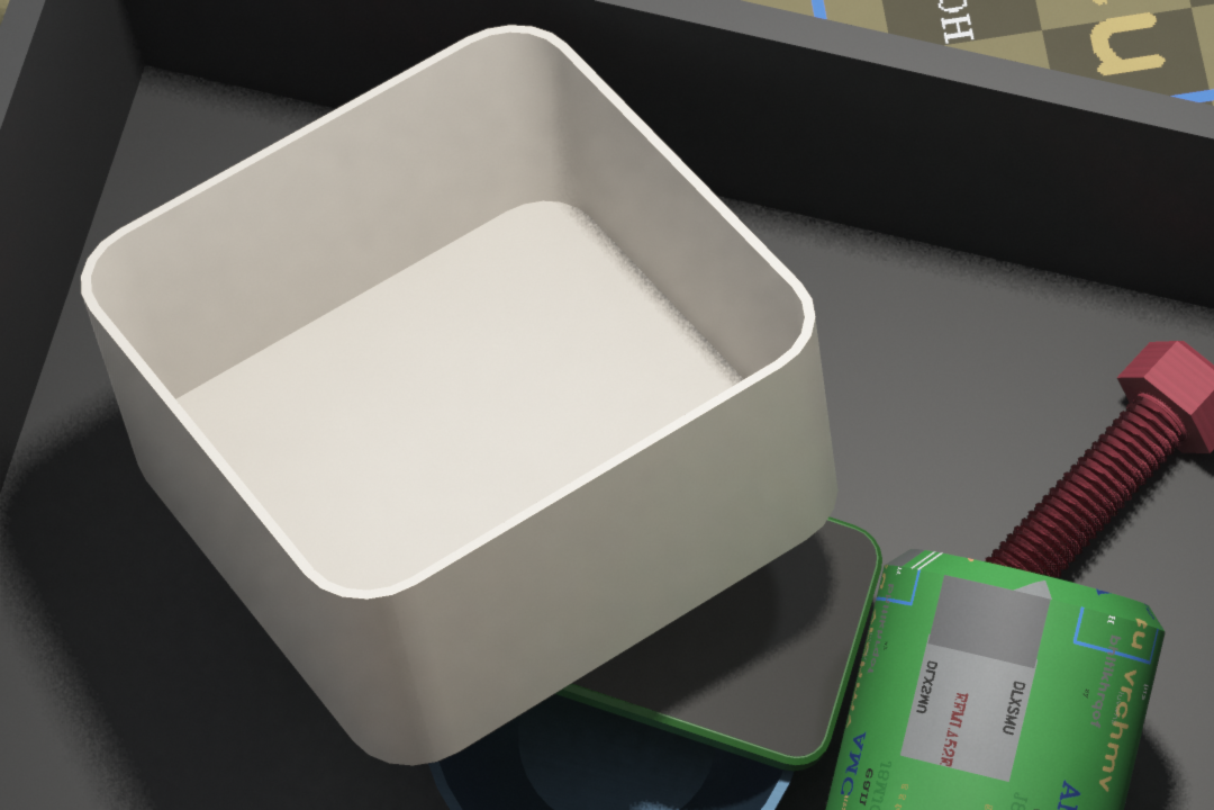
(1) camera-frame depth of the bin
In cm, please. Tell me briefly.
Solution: Roughly 122 cm.
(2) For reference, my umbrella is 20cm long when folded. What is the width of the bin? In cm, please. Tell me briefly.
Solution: The bin: about 18 cm.
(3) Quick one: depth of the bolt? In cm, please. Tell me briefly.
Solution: Roughly 126 cm from the viewpoint.
